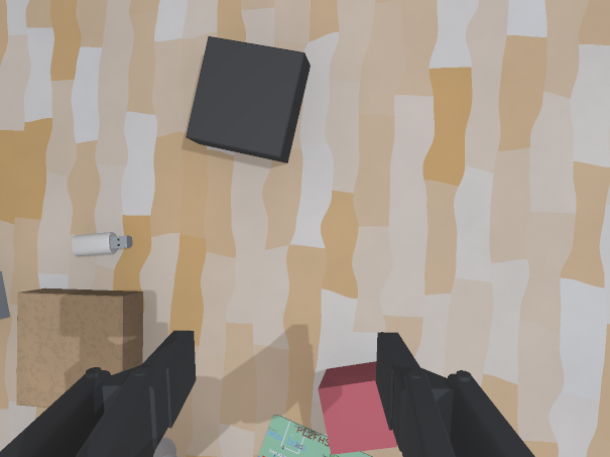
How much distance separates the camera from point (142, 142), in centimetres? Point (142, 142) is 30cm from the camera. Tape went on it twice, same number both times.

30 centimetres.

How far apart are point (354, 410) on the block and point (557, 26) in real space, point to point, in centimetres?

24.7 centimetres.

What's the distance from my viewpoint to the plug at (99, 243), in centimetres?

29.3 centimetres.

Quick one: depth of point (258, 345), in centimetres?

28.4 centimetres.

